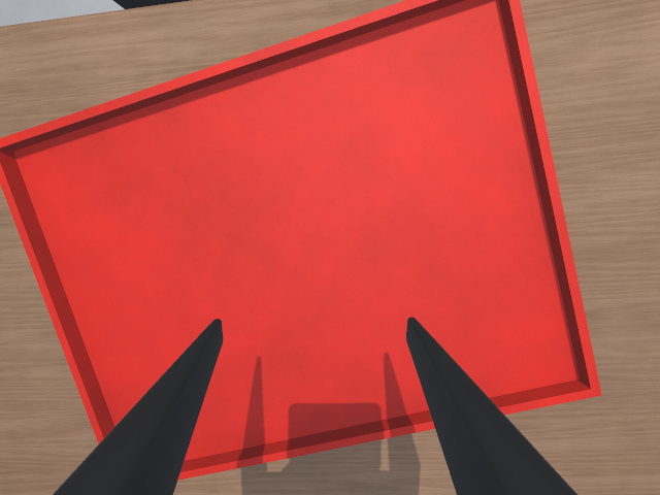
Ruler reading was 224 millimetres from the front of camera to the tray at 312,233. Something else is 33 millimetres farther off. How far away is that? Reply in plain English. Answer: Going by the figure you gave, it's 257 millimetres.
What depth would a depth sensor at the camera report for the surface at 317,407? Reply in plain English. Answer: 239 millimetres.
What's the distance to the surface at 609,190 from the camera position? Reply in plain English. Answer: The camera is 209 millimetres from the surface at 609,190.
